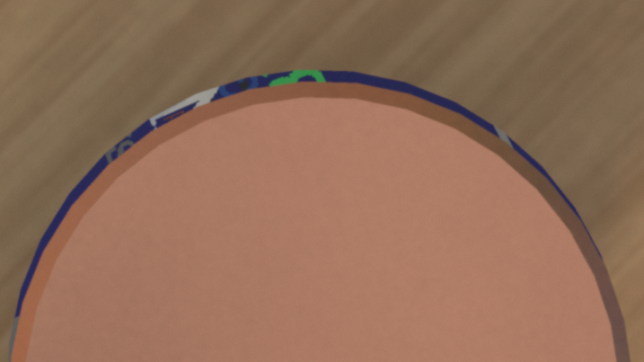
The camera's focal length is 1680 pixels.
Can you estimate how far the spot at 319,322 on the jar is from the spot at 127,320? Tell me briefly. Approximately 22 mm.
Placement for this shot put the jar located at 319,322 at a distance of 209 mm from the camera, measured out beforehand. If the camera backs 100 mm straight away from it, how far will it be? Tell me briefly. That would be 309 mm.
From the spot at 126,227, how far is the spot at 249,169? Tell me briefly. I get 17 mm.
